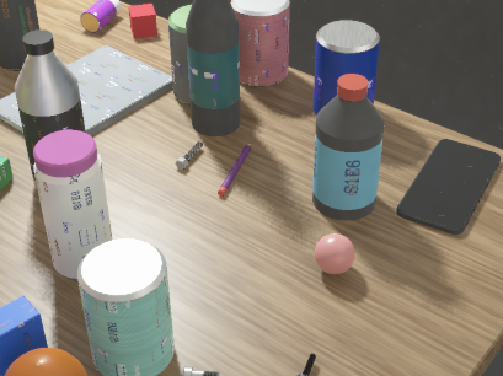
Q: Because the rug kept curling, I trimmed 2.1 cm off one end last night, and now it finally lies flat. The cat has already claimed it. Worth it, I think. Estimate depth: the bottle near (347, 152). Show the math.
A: Real size ≈ 6.6 cm
Edges: (315, 144), (380, 150)
Apparent size = √((380 − 315)² + (150 − 144)²) = 65 px
Focal length ≈ 870 px
Depth = focal length × real size ÷ apparent size = 870 × 6.6 ÷ 65 = 88.3 cm
